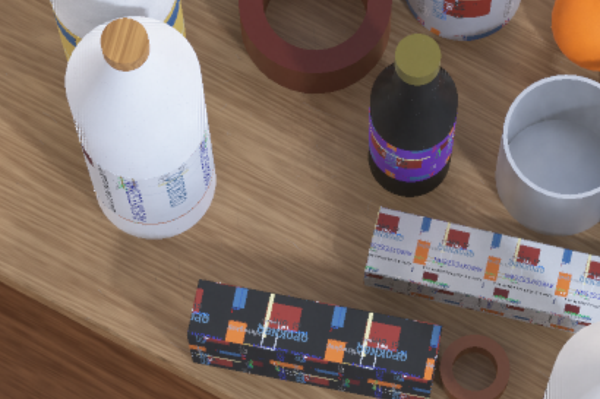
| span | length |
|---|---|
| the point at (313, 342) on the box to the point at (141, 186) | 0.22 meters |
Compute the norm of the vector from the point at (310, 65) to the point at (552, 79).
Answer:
0.25 meters.
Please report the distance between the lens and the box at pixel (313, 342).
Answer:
2.68 meters.
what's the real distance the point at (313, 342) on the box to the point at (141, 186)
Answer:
0.22 meters.
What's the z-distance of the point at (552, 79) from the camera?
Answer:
2.74 meters.
